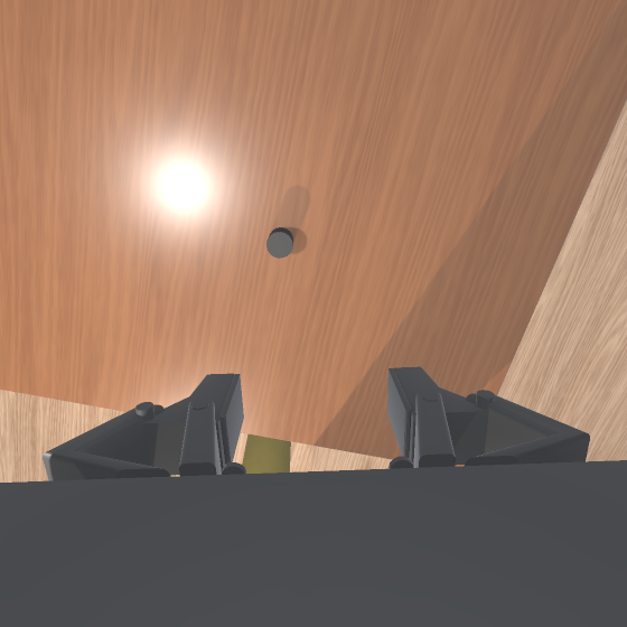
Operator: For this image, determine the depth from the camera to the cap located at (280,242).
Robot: approximately 16.7 inches
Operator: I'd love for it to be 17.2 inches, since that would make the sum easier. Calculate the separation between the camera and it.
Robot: approximately 16.7 inches
